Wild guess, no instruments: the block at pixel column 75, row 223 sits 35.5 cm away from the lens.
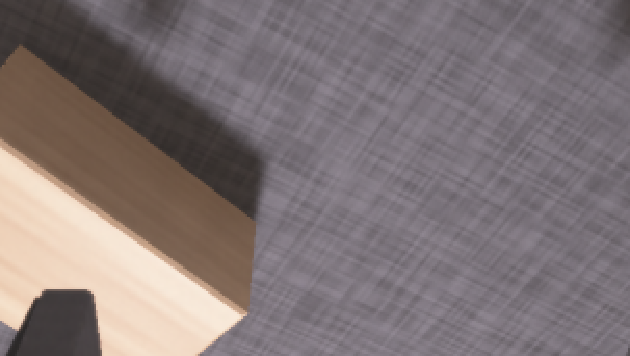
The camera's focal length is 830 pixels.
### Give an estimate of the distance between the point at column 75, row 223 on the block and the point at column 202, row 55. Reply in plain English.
Going straight from the point at column 75, row 223 on the block to the point at column 202, row 55 covers 3.6 cm.

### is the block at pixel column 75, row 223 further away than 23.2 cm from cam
No

